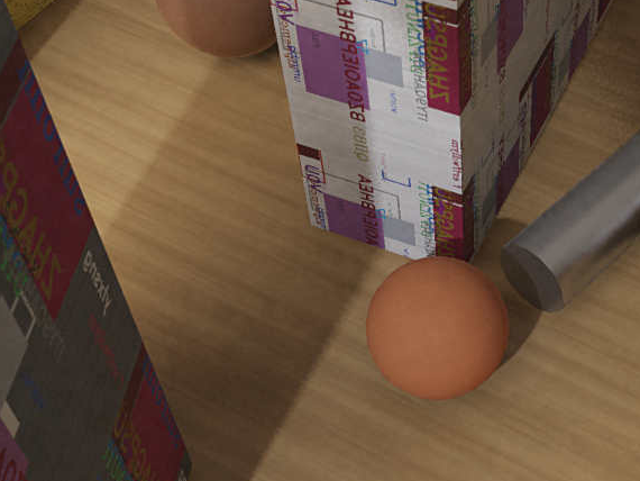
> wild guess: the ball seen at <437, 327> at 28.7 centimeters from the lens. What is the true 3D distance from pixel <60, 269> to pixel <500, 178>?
roughly 18.2 centimeters
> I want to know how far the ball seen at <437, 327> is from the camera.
Roughly 33.4 centimeters from the viewpoint.
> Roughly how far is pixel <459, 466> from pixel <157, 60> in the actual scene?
It comes to 21.4 centimeters.
